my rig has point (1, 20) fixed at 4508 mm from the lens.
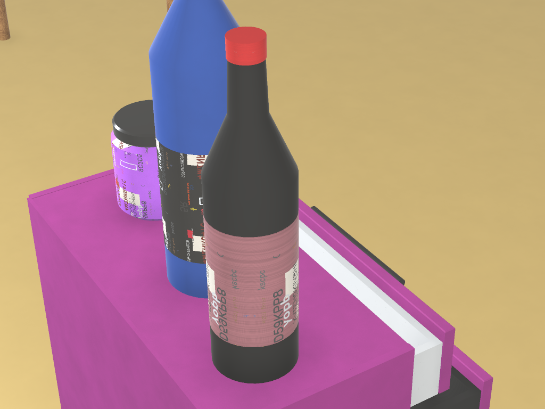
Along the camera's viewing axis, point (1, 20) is 4508 mm out.
